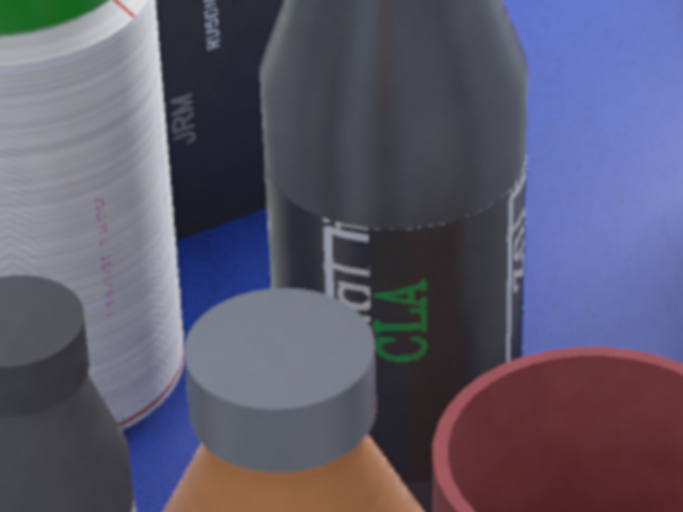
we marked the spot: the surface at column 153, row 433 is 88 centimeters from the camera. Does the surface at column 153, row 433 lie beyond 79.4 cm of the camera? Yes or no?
Yes
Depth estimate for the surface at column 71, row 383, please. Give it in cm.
66.4 cm
